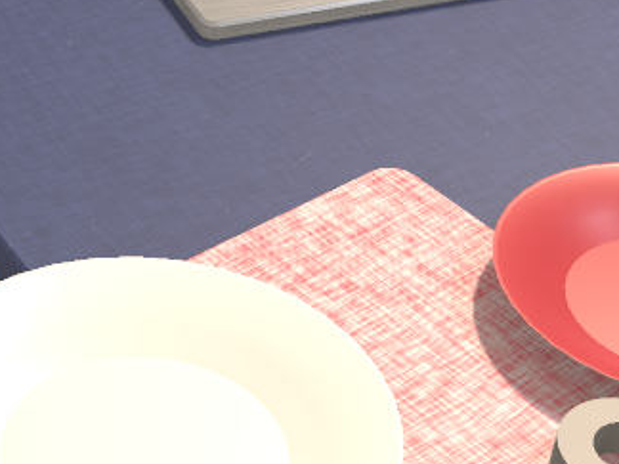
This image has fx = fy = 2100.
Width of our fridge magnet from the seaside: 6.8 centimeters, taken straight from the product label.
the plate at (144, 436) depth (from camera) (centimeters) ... 89.6
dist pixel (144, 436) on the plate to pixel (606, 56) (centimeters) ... 42.3
